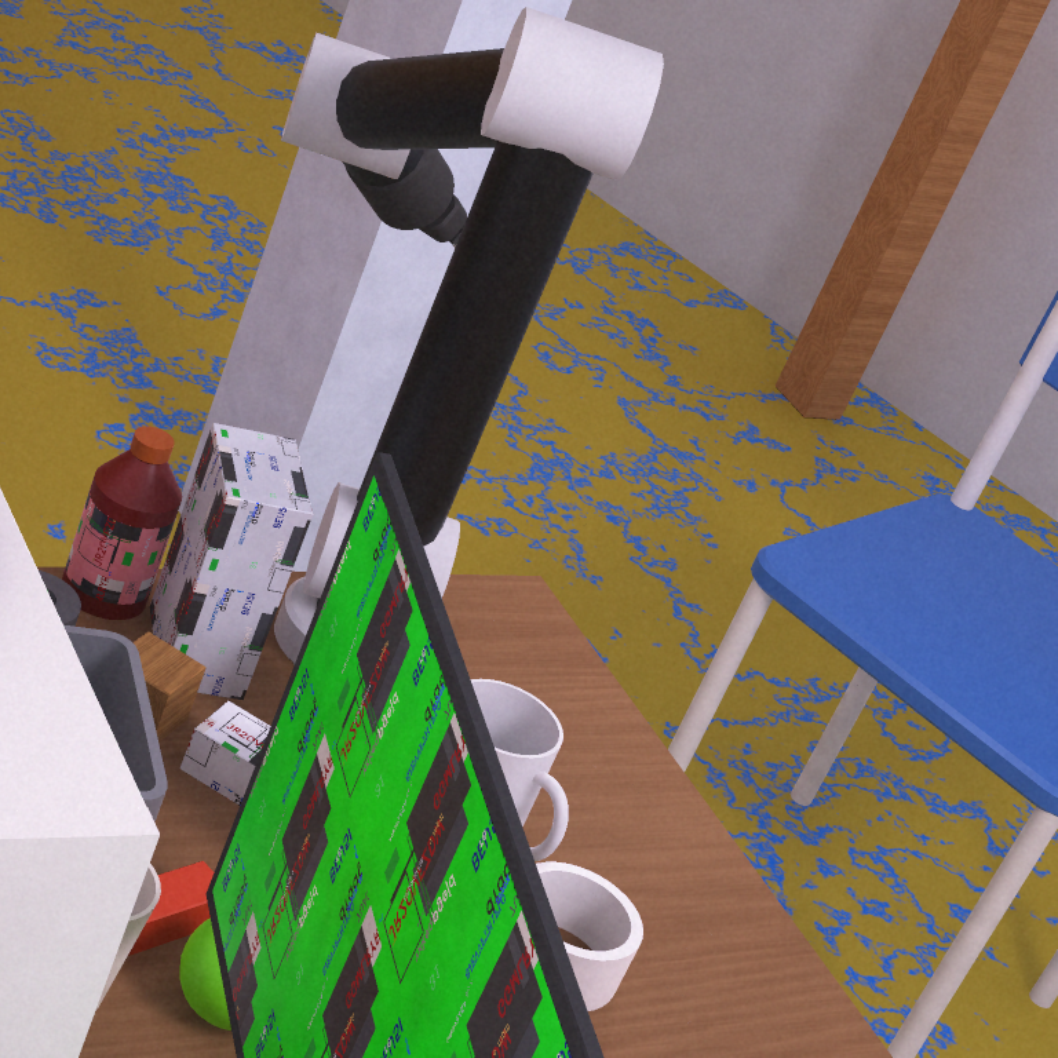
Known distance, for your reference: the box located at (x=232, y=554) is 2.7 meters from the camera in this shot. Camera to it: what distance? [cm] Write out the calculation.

Depth = 270.0 cm (as stated)
No estimate is needed, so the answer is 270.0 cm.
